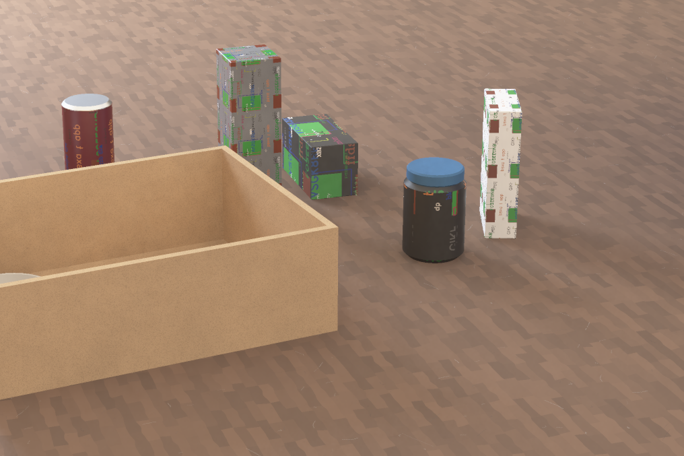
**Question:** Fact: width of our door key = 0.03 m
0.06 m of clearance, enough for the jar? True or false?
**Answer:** false

